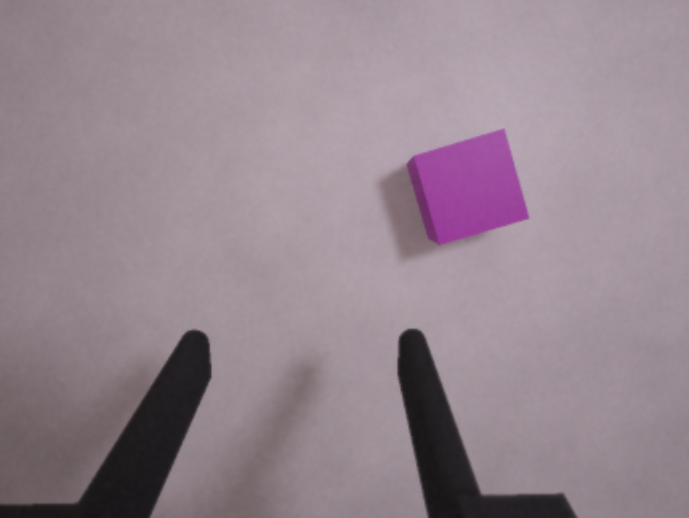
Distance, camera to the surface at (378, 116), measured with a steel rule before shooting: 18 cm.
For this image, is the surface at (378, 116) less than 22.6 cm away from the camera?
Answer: Yes.
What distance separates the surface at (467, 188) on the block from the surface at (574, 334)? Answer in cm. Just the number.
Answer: 7.8
